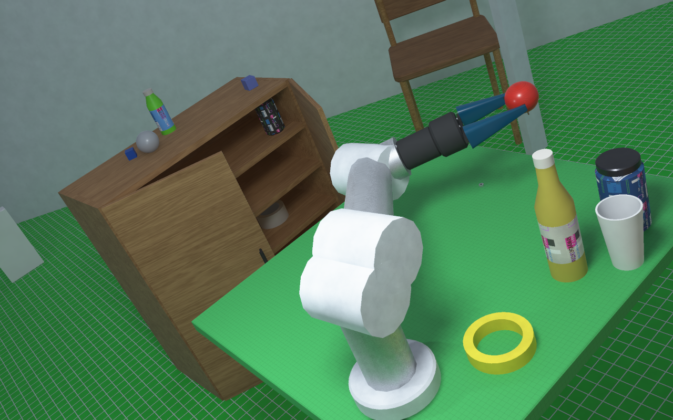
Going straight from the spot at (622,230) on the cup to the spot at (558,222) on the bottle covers 9.6 cm.
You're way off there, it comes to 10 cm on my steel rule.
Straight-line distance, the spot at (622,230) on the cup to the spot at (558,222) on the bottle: 10 cm.
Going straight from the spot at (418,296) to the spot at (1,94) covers 348.1 cm.
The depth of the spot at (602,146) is 265.4 cm.
